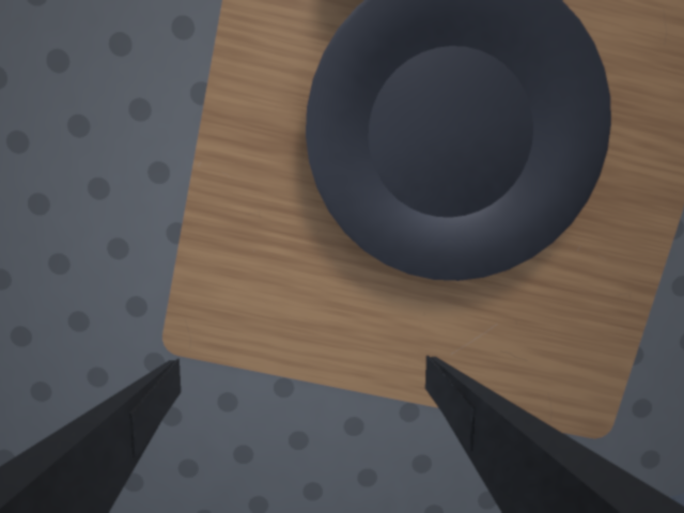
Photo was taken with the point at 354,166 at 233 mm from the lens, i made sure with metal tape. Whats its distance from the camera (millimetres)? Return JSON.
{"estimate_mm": 233}
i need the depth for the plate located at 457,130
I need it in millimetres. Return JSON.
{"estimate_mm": 245}
